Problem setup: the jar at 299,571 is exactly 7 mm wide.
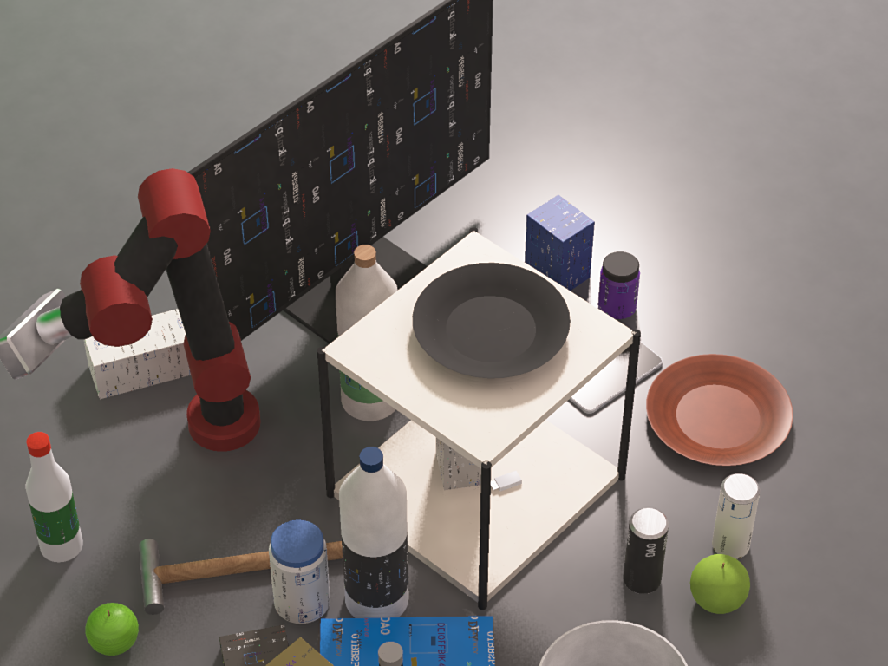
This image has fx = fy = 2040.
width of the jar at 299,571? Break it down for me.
7 mm can't be right, so I'll go by the picture.
Distance from the camera ≈ 272.1 cm
Edge pixels: (272, 573), (327, 569)
Size in pixels = √((327 - 272)² + (573 - 569)²) = 55 px
Physical size = distance from the camera × size in pixels / focal length = 272.1 × 55 / 2040 = 7.3 cm
